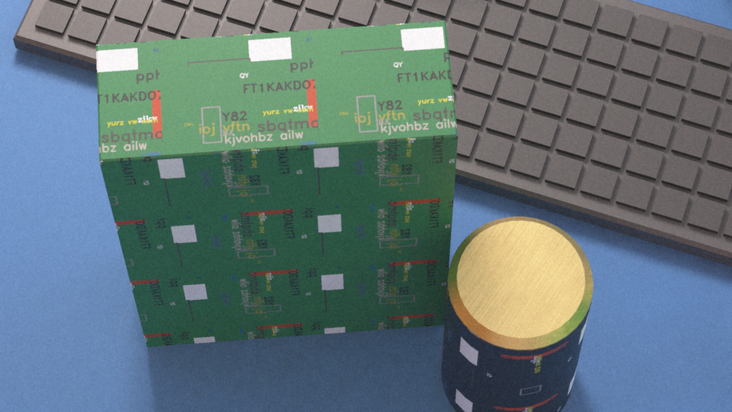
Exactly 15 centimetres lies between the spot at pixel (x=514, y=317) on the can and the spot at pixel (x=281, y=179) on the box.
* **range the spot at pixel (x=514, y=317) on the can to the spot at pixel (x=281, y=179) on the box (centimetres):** 15
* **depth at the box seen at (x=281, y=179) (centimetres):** 114
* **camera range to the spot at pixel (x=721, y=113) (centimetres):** 138
